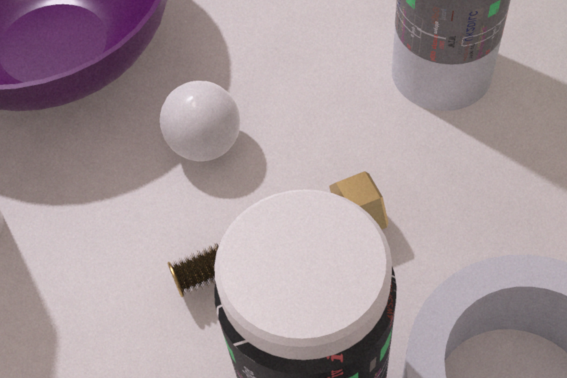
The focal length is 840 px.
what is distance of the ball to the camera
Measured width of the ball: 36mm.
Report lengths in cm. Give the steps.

Real span = 3.6 cm (from the question)
Edges: (160, 121), (240, 121)
Span in the image = 240 - 160 = 80 px
Depth = focal length * real span / span in the image = 840 * 3.6 / 80 = 37.8 cm
